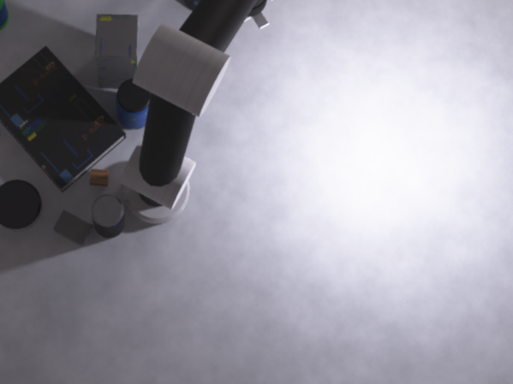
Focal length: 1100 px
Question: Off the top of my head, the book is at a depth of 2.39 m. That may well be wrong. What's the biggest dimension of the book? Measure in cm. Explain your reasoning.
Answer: Depth ~ 191.1 cm
Edges: (14, 72), (95, 164)
Span in pixels = sqrt((95 - 14)**2 + (164 - 72)**2) = 123 px
Real span = depth * span in pixels / focal length = 191.1 * 123 / 1100 = 21.4 cm
